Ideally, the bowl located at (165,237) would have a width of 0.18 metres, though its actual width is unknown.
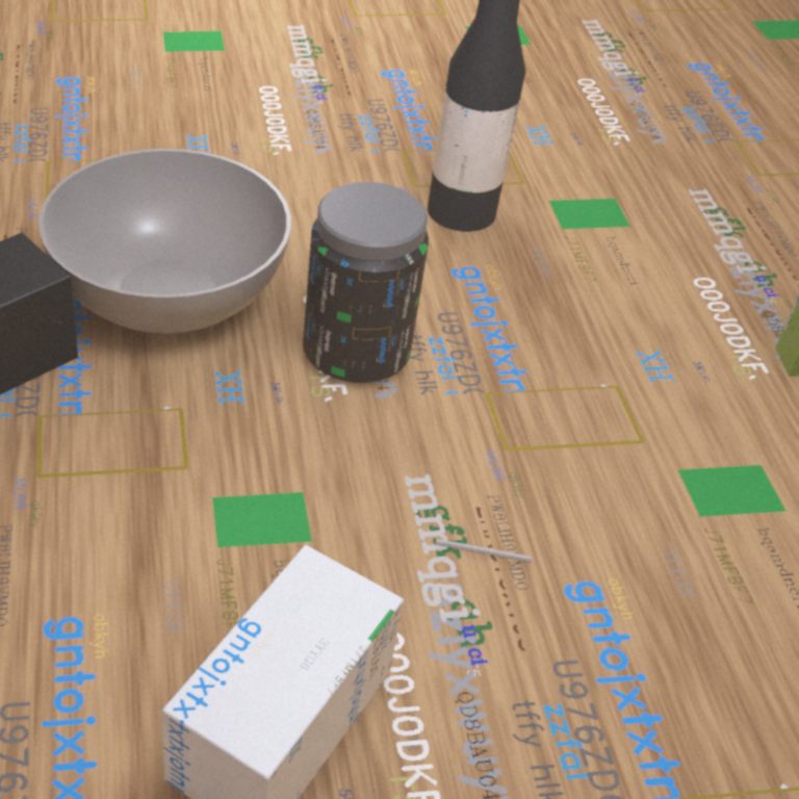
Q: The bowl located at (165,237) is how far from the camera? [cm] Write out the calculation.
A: True size ≈ 18.4 cm
Opposite edges: (42, 240), (287, 240)
Size in pixels = 287 - 42 = 245 px
Focal length ≈ 1220 px
Depth = focal length × true size / size in pixels = 1220 × 18.4 / 245 = 91.6 cm
